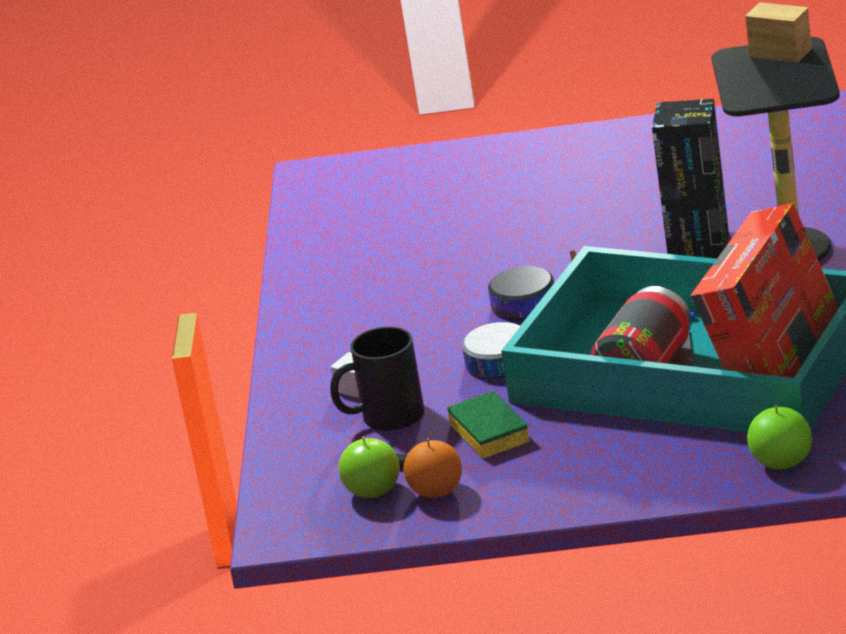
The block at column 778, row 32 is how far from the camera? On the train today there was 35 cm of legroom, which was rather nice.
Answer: around 387 cm
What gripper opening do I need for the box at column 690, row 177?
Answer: around 8 cm
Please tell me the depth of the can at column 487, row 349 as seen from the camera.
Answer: around 381 cm
